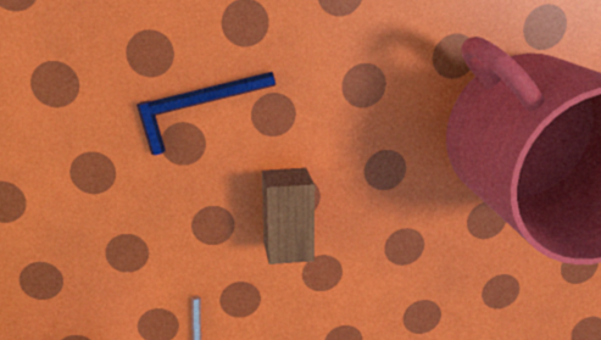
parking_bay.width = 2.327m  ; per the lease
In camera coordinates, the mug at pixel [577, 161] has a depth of 0.414m.
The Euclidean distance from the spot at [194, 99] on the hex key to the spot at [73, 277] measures 0.133m.
